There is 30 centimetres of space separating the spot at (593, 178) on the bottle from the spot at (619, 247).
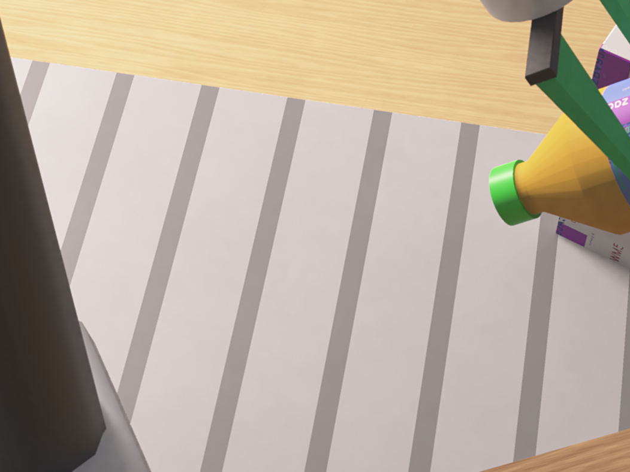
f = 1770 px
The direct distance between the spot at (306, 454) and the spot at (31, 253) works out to 44.8 centimetres.
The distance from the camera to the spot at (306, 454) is 119.3 centimetres.
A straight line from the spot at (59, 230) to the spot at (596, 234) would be 39.3 centimetres long.
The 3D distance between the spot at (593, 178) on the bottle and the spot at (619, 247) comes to 30 centimetres.
